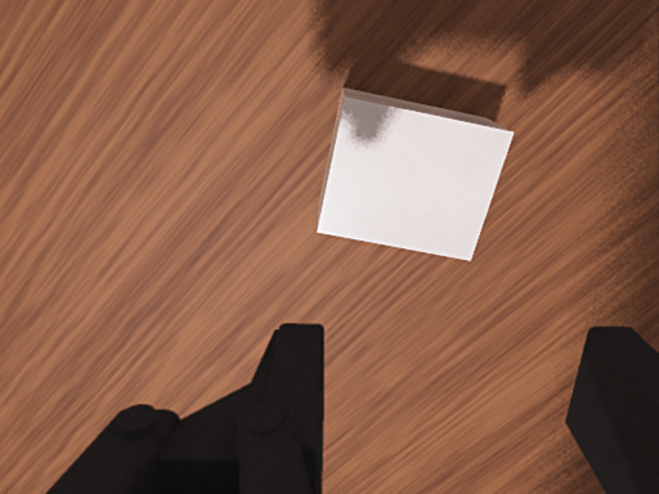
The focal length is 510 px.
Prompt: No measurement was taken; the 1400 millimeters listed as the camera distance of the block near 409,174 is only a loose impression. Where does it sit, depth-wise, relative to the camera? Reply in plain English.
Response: Approximately 165 millimeters.

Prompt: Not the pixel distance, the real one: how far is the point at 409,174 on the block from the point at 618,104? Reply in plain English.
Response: Somewhere around 87 millimeters.

